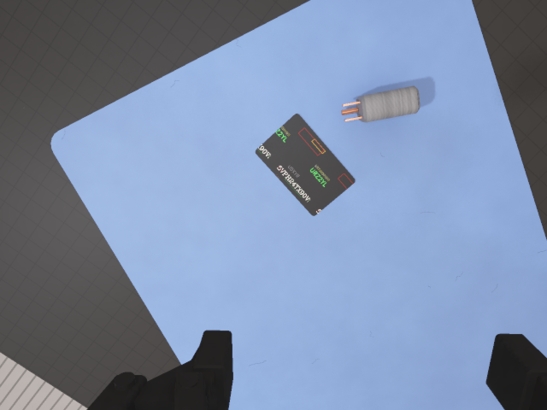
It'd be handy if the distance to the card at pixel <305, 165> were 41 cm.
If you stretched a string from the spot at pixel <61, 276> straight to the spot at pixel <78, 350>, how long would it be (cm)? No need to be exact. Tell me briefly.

About 9 cm apart.

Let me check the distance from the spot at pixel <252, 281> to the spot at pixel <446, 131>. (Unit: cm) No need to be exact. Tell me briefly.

approx 24 cm

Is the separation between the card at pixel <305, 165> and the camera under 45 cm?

Yep

